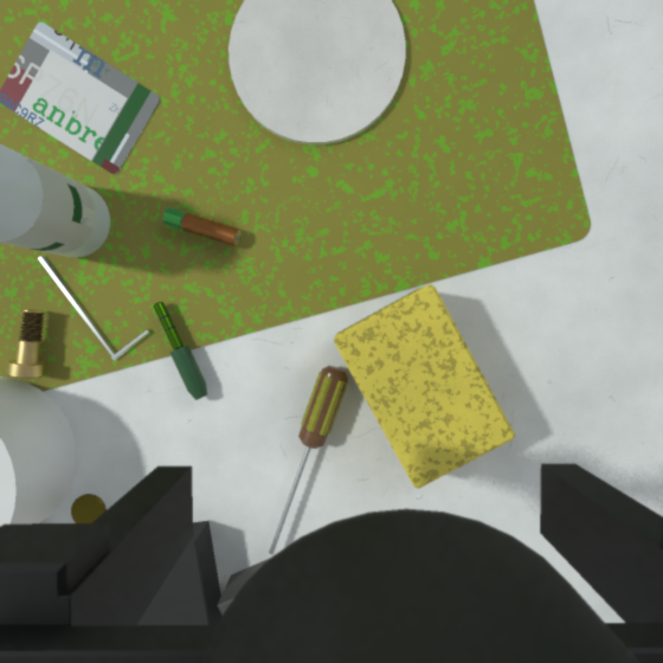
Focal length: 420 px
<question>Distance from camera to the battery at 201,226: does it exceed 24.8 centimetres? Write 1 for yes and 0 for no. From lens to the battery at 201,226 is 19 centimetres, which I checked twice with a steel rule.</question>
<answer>0.</answer>
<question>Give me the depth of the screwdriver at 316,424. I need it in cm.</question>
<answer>18.7 centimetres.</answer>
